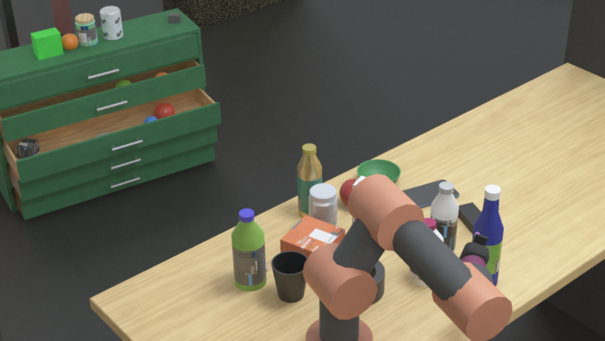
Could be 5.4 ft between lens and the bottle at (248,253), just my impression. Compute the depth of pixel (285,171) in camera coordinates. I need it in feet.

It's roughly 13 ft from the lens.

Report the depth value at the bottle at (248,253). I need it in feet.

Looks like 6.5 ft.

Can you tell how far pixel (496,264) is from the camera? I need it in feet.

Estimated at 6.6 ft.

